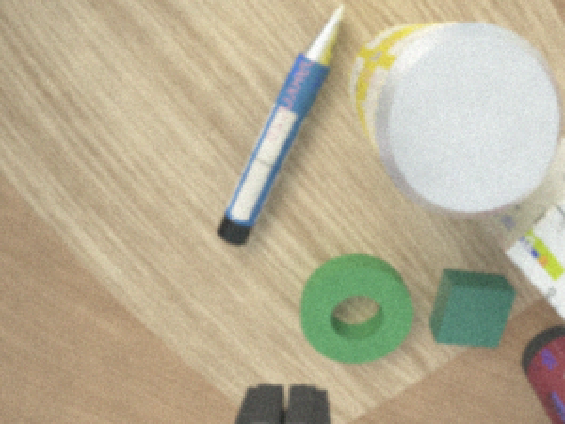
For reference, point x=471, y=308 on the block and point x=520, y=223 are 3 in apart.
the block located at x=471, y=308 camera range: 10.7 in
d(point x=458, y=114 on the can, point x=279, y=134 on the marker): 4.7 in
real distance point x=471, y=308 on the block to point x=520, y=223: 3 in
